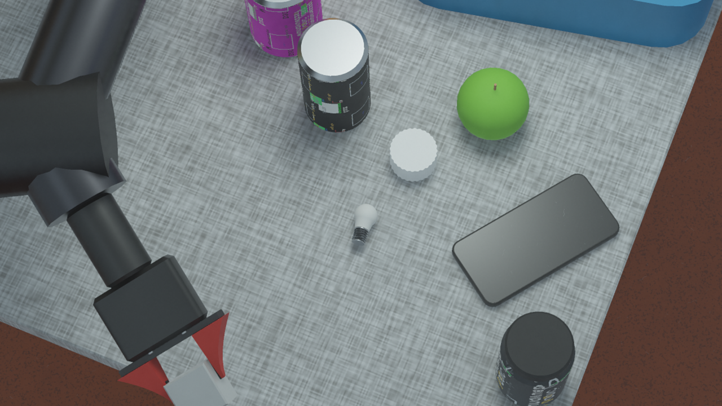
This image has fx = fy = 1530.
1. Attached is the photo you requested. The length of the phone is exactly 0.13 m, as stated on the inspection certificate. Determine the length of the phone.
0.13 m
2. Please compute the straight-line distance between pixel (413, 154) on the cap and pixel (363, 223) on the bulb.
Around 0.07 m
